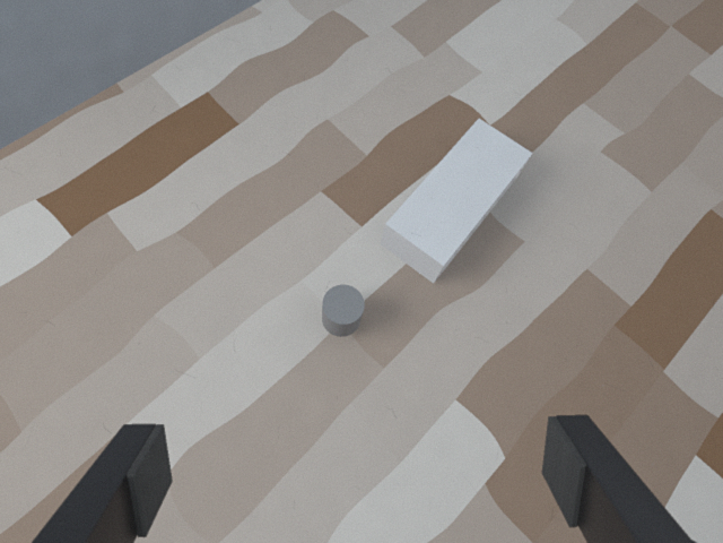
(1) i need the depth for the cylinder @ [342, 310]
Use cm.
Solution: about 37.3 cm
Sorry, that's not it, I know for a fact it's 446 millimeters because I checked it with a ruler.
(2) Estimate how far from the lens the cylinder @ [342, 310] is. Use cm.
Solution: 44.6 cm
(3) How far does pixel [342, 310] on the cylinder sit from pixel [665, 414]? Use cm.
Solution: about 31 cm
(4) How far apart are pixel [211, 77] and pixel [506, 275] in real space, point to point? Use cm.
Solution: about 38.7 cm
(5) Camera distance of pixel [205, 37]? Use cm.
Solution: about 60.3 cm
